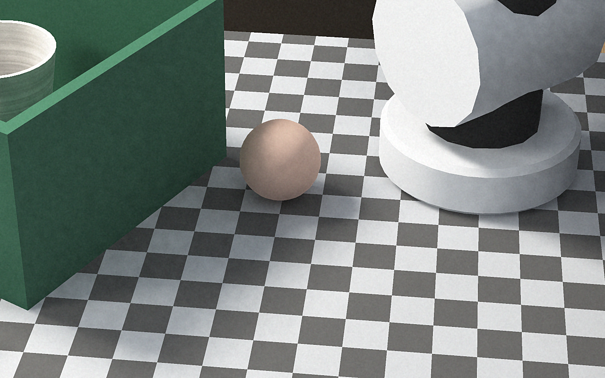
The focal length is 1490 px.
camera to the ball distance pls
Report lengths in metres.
0.928

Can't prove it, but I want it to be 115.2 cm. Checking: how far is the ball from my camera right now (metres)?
0.928

